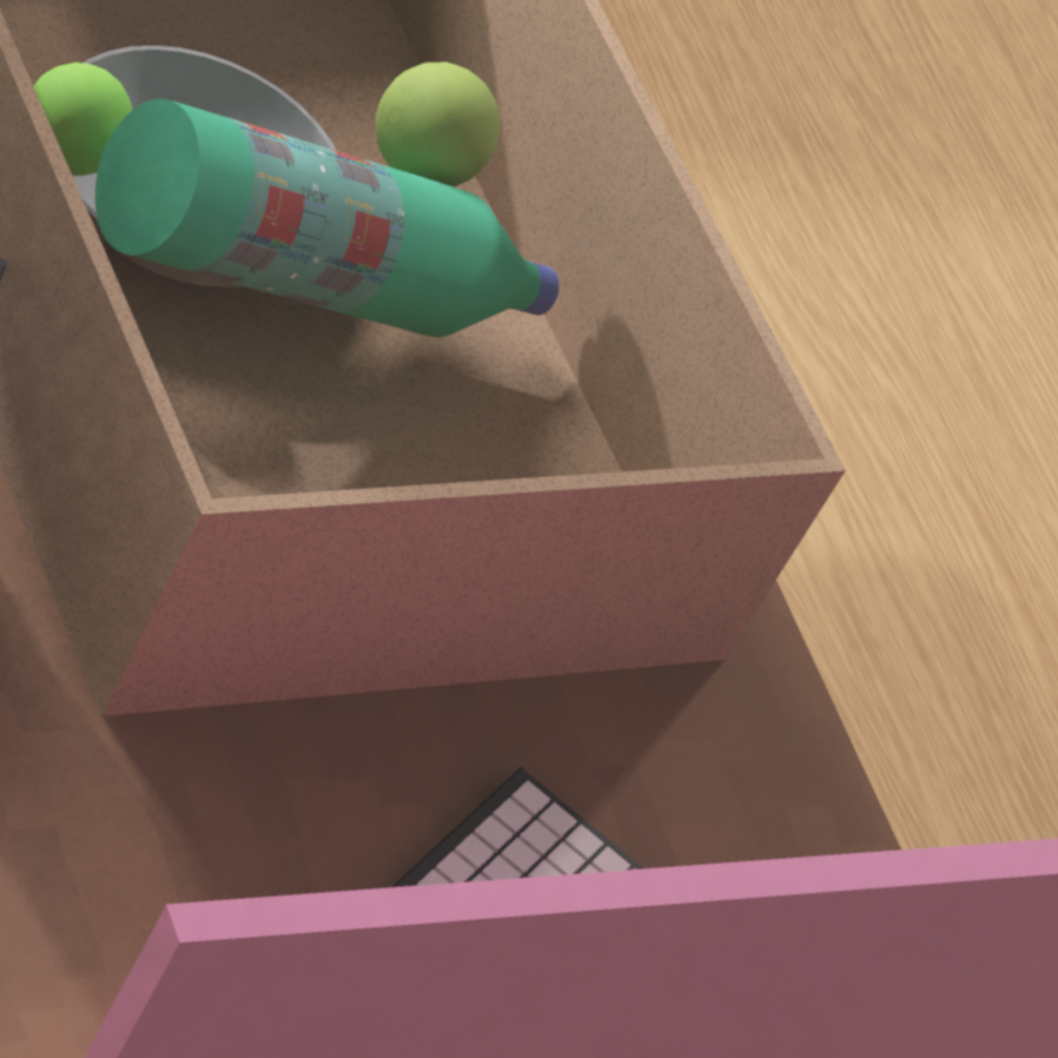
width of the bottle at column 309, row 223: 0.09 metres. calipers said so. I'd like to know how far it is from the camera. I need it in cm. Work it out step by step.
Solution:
Actual span ≈ 9.0 cm, as given
Edges: (307, 303), (349, 155)
Span in the image = √((349 - 307)² + (303 - 155)²) = 154 px
Focal length ≈ 4710 px
Distance from the camera = focal length · actual span / span in the image = 4710 · 9.0 / 154 = 275.3 cm
